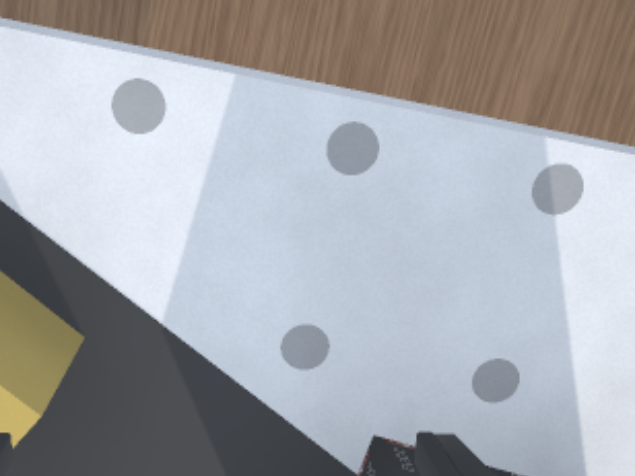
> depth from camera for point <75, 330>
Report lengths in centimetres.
~15.6 cm.
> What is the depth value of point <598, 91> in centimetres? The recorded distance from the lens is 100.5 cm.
100.5 cm.
